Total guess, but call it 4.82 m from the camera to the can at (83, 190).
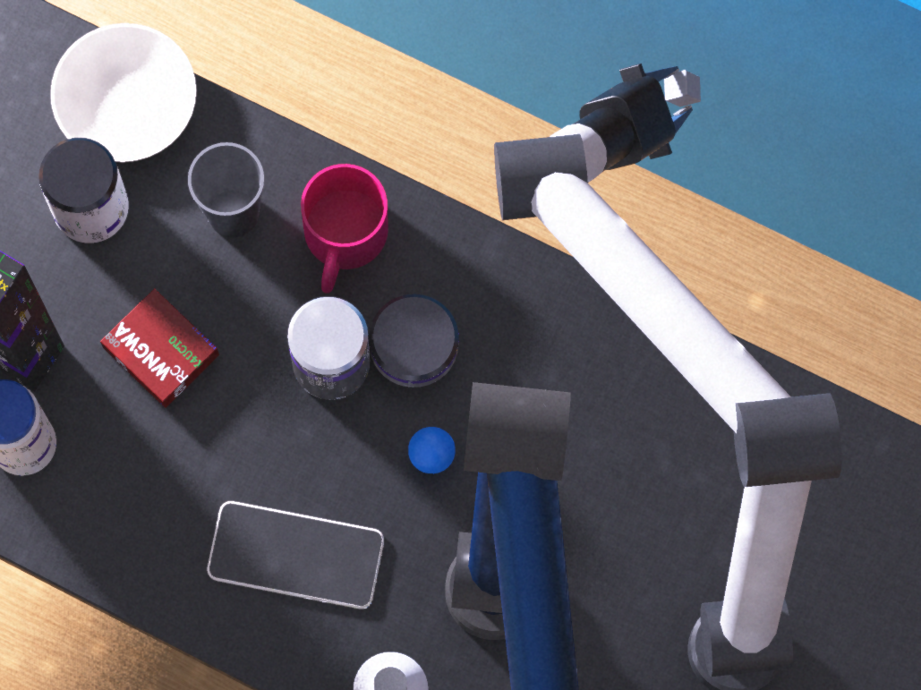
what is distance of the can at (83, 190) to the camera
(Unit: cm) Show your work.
Real size: about 7.1 cm
Edge pixels: (47, 202), (120, 178)
Size in the image = sqrt((120 - 47)^2 + (202 - 178)^2) = 77 px
Focal length: about 2810 px
Depth = focal length * real size / size in the image = 2810 * 7.1 / 77 = 259.1 cm
